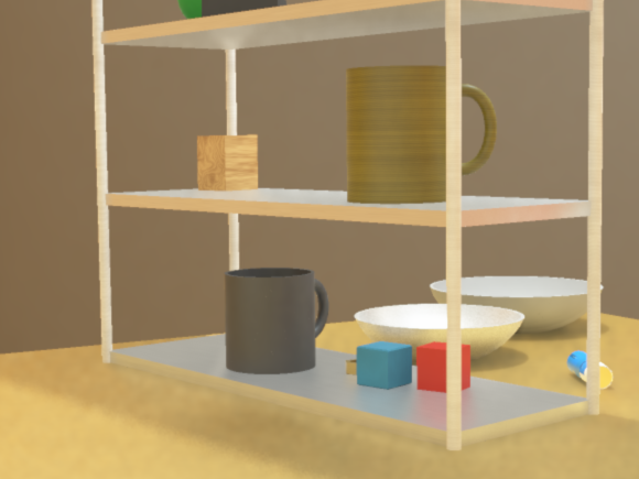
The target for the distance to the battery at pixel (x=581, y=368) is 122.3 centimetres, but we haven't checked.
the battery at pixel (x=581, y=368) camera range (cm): 106.8
